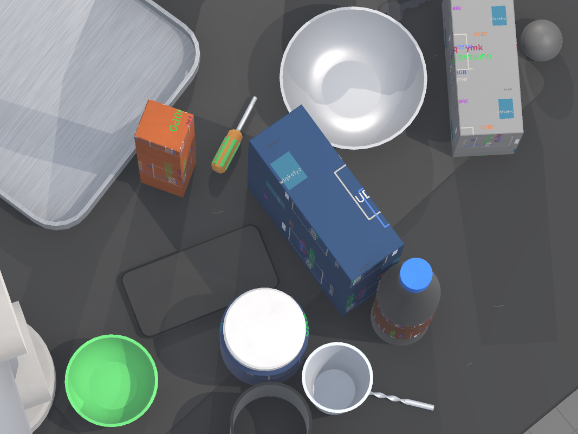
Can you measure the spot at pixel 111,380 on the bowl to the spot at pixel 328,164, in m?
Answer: approx. 0.34 m
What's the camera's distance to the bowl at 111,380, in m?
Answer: approx. 2.62 m
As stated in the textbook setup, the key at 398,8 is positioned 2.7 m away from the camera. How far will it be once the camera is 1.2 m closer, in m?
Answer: 1.5 m
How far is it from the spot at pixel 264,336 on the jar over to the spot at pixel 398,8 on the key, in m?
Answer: approx. 0.4 m
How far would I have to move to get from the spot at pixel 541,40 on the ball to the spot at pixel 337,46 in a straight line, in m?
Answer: approx. 0.21 m
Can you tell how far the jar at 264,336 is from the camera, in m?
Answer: approx. 2.53 m
